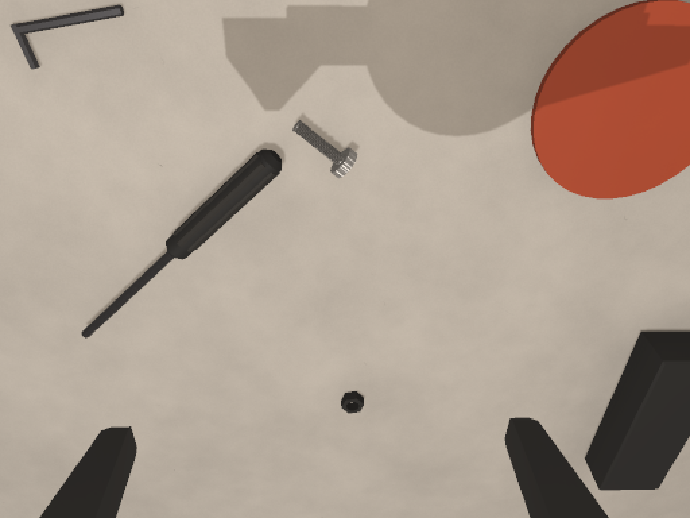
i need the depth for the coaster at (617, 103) About 0.244 meters.
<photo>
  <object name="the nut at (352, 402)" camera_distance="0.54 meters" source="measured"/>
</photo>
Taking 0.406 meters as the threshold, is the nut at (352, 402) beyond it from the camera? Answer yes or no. Yes.
